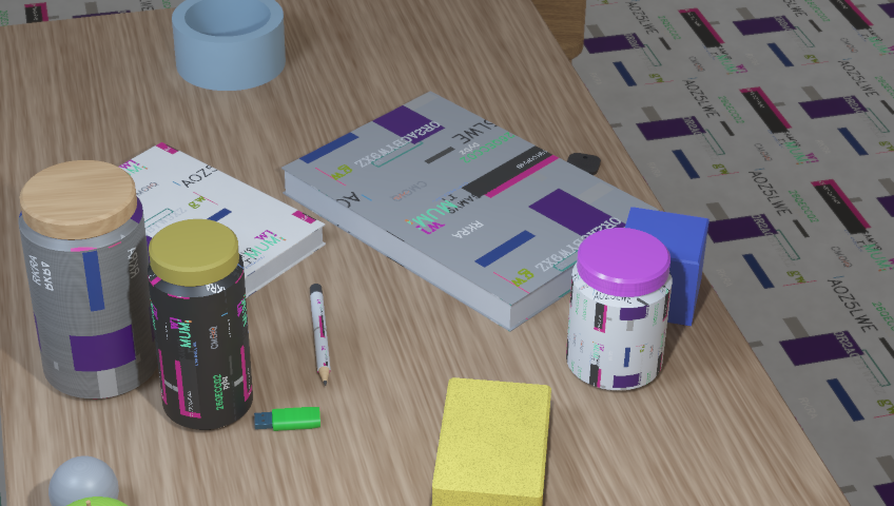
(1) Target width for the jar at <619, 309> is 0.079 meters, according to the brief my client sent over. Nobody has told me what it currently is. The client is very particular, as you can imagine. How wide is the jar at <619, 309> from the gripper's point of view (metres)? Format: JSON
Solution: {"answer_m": 0.066}
